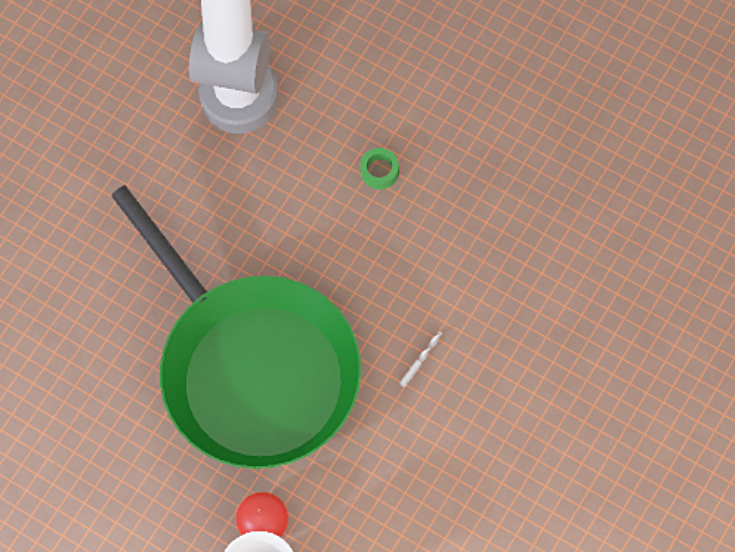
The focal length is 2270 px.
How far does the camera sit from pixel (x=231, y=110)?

Approximately 281 centimeters.

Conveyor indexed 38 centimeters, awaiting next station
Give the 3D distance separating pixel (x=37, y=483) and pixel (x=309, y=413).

Approximately 33 centimeters.

